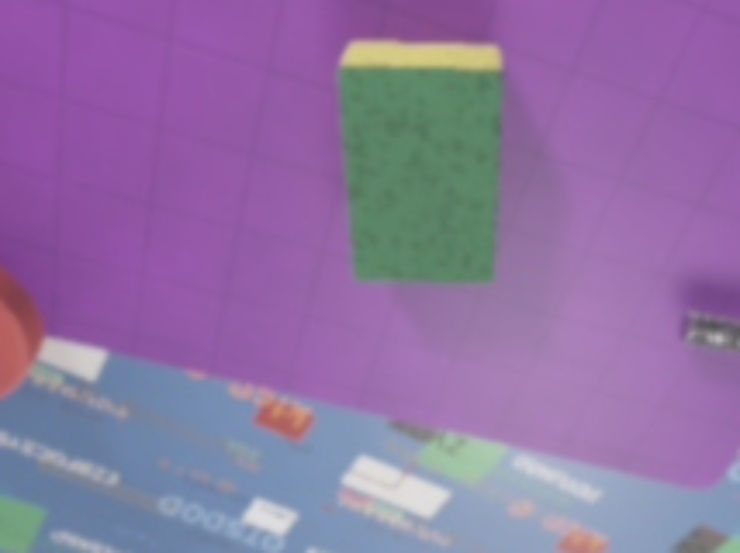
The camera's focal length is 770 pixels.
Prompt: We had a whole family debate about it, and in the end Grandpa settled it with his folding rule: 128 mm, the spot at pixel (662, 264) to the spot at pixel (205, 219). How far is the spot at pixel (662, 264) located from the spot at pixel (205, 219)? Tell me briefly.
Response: From the spot at pixel (662, 264) to the spot at pixel (205, 219) it is 128 mm.

